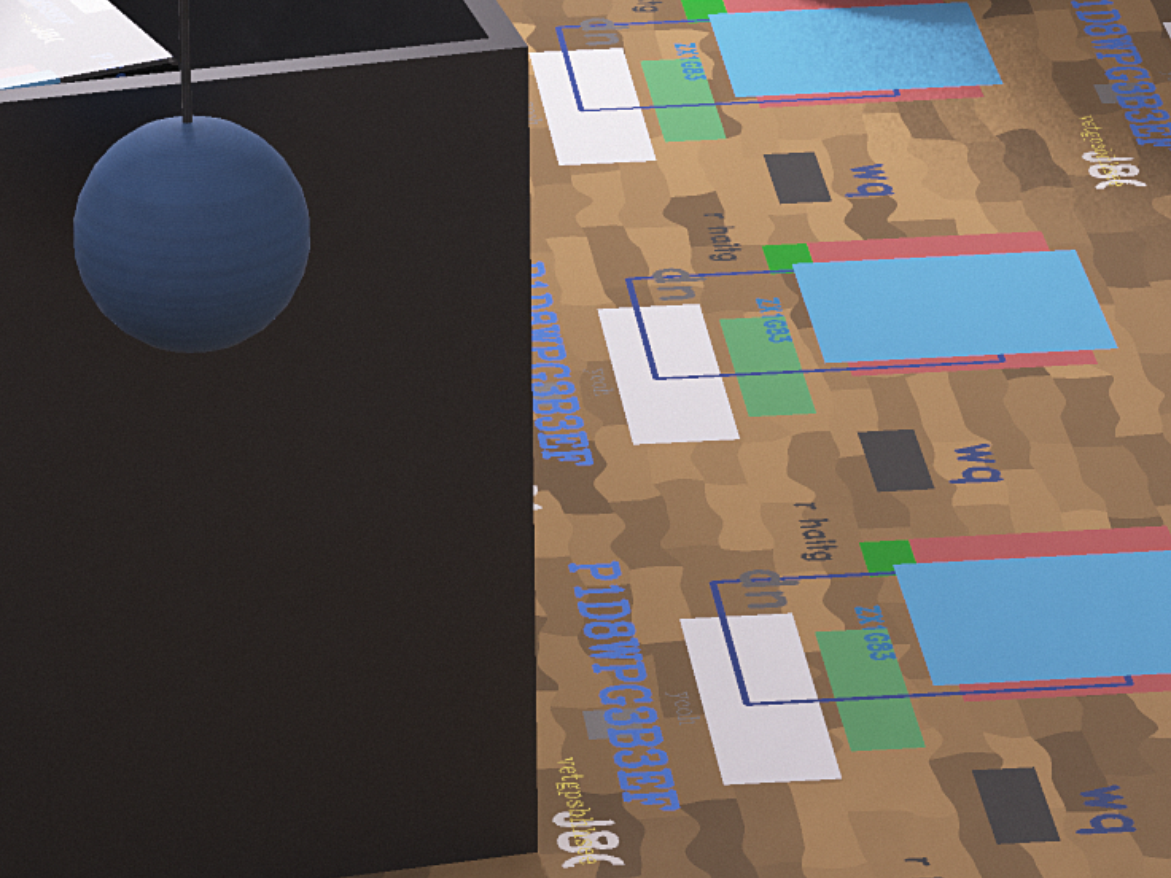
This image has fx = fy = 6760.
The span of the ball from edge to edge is 4.2cm.
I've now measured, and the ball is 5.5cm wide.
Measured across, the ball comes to 5.5cm.
